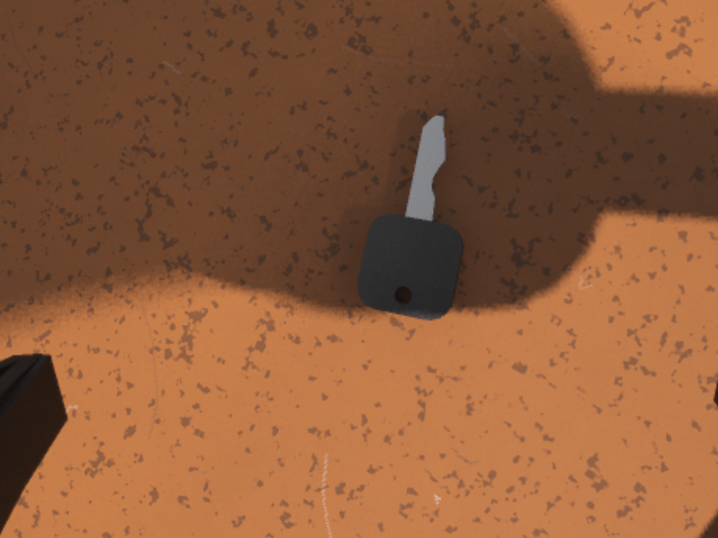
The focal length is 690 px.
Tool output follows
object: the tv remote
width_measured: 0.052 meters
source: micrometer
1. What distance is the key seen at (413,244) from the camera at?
0.155 meters
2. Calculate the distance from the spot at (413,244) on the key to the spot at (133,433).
0.083 meters
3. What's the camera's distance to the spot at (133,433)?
0.173 meters
